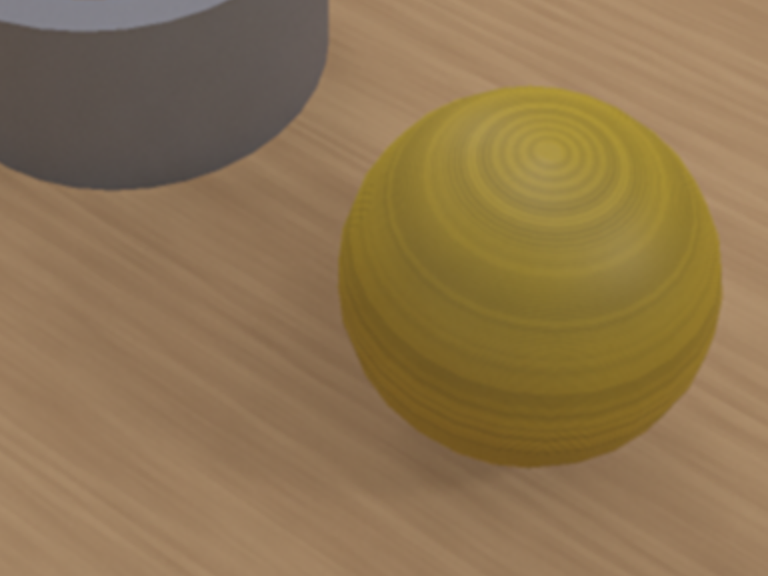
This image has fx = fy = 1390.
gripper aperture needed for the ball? I'd estimate 0.063 metres.
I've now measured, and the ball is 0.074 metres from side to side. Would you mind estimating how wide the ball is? I'll go with the given 0.074 metres.
